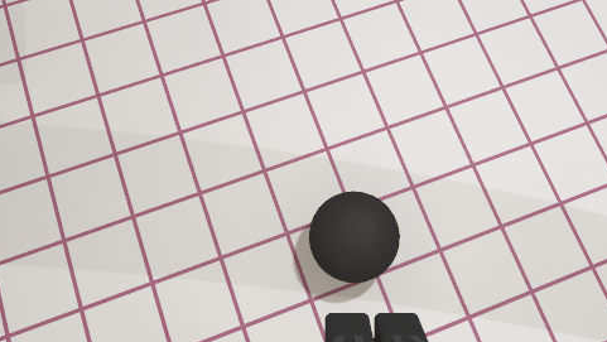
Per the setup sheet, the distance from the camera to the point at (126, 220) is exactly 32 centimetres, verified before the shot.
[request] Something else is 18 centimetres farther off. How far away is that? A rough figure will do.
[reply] That would be 50 centimetres.
